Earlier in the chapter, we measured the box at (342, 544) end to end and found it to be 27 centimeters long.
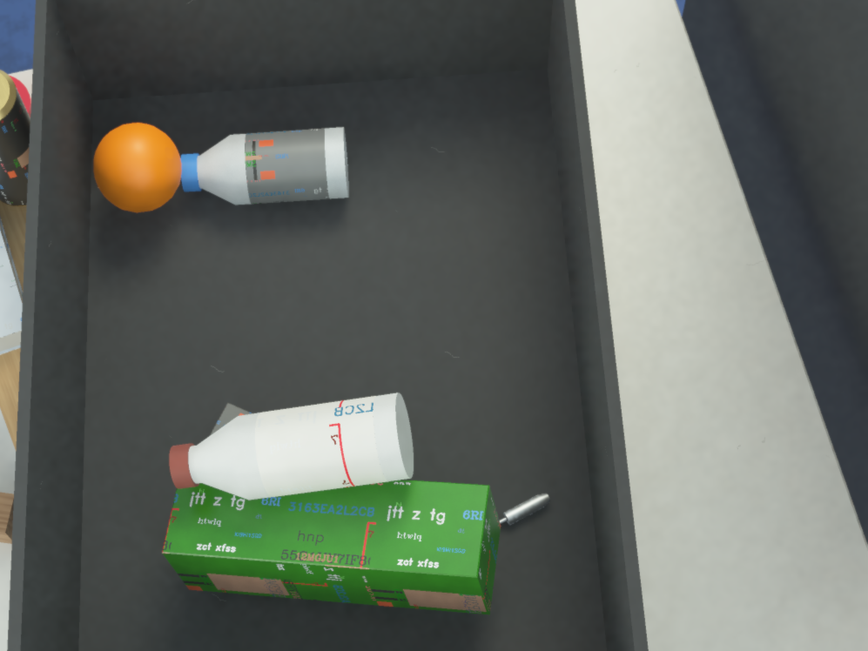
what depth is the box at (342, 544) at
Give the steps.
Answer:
Real span = 27.0 cm (from the question)
Opposite edges: (169, 523), (497, 550)
Span in pixels = sqrt((497 - 169)**2 + (550 - 523)**2) = 329 px
Focal length ~ 1660 px
Depth = focal length * real span / span in pixels = 1660 * 27.0 / 329 = 136.2 cm
